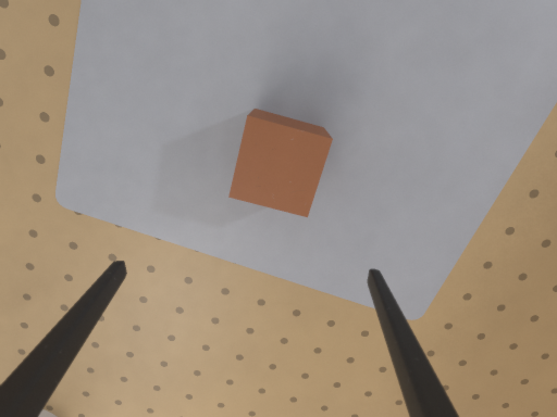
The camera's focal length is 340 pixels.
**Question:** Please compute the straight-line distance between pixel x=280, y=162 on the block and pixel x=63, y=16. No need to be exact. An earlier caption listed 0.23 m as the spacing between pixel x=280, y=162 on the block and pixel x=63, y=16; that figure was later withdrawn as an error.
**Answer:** 0.18 m

